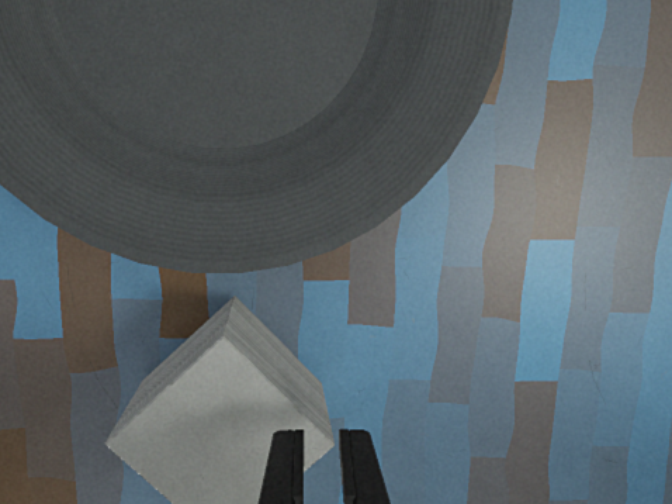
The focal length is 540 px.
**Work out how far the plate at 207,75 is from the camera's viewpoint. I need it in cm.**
14.7 centimetres.

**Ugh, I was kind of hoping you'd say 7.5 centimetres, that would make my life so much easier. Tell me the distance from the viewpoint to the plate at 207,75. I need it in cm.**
14.7 centimetres.

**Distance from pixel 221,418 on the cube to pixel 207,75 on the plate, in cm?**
9.1 centimetres.

